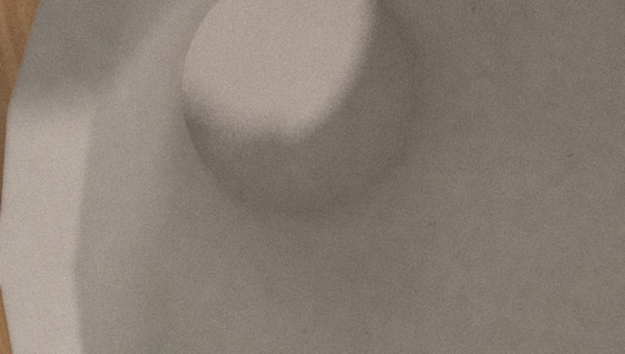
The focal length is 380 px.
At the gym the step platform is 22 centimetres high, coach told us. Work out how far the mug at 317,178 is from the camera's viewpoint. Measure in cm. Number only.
13
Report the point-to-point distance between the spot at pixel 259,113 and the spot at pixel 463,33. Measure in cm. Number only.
6
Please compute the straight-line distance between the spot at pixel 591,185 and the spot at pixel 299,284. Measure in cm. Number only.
7
